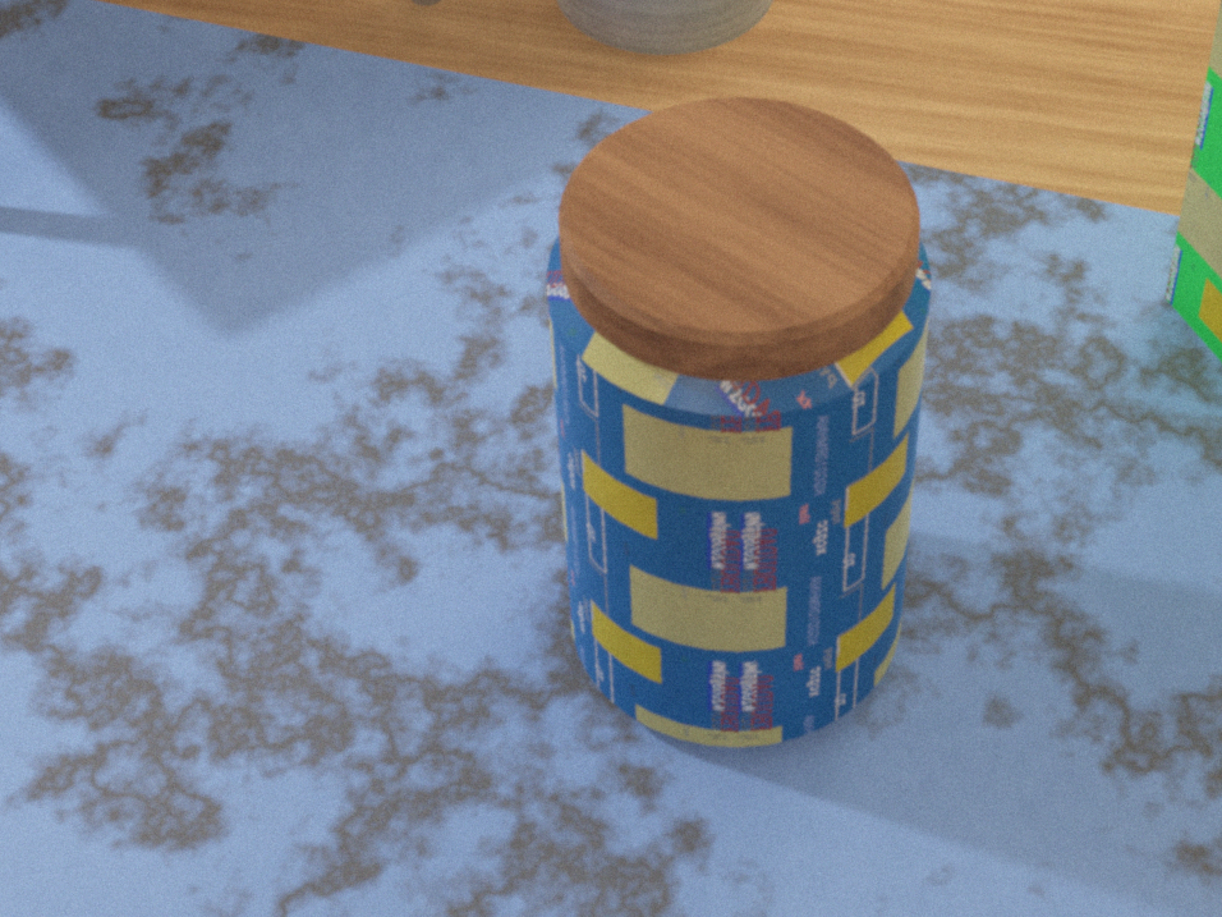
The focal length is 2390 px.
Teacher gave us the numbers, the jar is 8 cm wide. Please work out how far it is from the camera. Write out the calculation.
True size = 8.0 cm (given)
Opposite edges: (557, 434), (919, 408)
Size in pixels = √((919 - 557)² + (434 - 408)²) = 363 px
Depth = focal length · true size / size in pixels = 2390 · 8.0 / 363 = 52.7 cm
